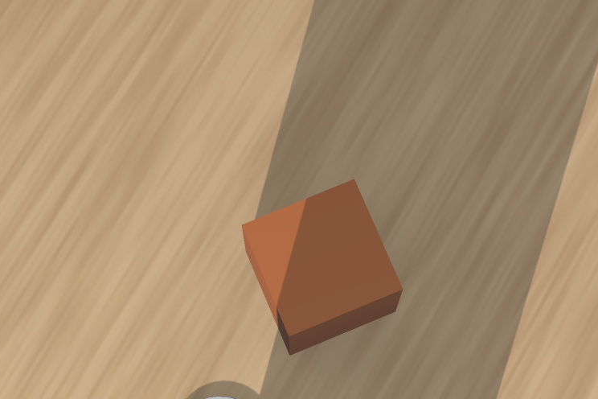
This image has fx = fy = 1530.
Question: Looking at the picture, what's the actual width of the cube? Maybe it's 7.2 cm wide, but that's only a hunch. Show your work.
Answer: Depth: about 36.7 cm
Opposite edges: (263, 291), (381, 241)
Apparent size = sqrt((381 - 263)^2 + (291 - 241)^2) = 128 px
Real size = depth * apparent size / focal length = 36.7 * 128 / 1530 = 3.1 cm
